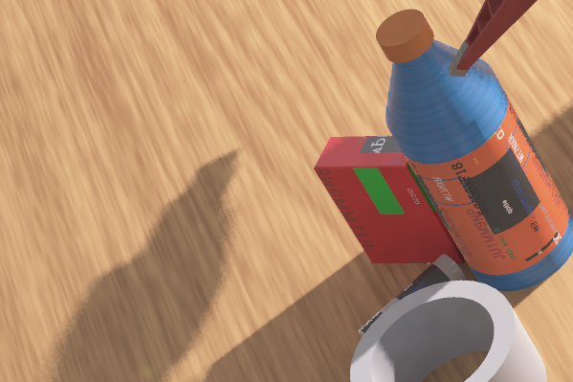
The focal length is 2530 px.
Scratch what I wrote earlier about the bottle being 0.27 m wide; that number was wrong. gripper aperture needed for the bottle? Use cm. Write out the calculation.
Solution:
Depth ~ 145.2 cm
Edges: (416, 175), (518, 119)
Apparent size = sqrt((518 - 416)**2 + (175 - 119)**2) = 116 px
Real size = depth * apparent size / focal length = 145.2 * 116 / 2530 = 6.7 cm
